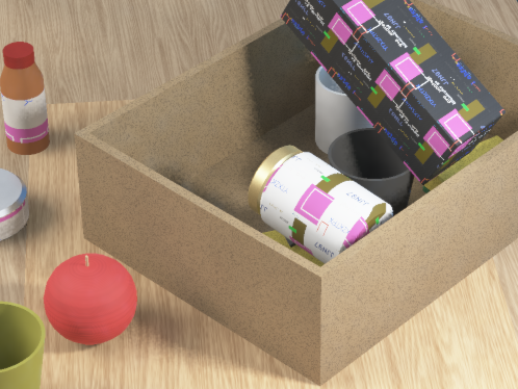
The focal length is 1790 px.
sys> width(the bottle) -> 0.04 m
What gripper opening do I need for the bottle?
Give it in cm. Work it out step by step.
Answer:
Actual size ≈ 4.0 cm, as given
There's nothing to calculate: the width is 4.0 cm.
